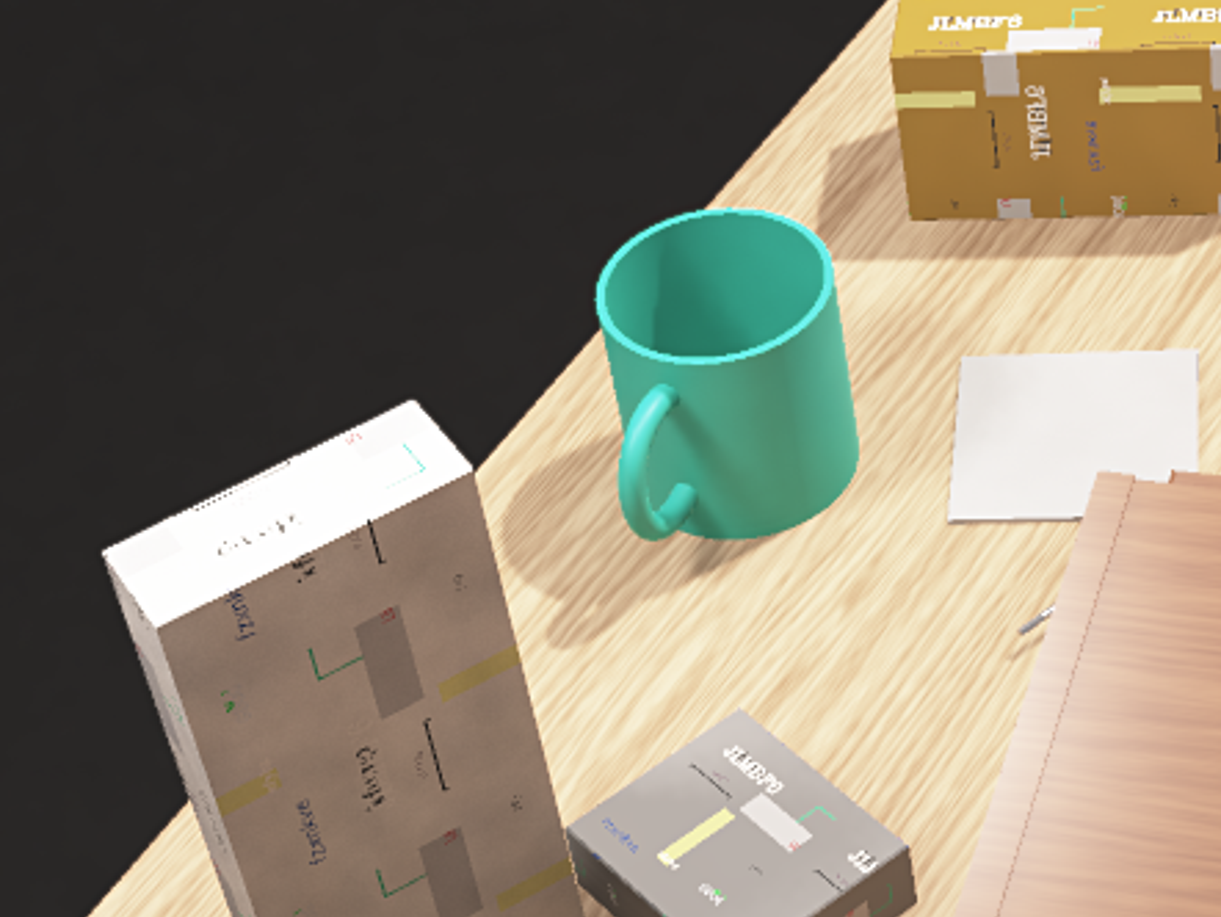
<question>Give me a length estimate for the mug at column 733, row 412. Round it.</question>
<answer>12cm.</answer>
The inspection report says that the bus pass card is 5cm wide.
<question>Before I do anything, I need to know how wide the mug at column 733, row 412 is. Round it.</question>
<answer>8cm.</answer>
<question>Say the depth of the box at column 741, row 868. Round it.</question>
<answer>111cm.</answer>
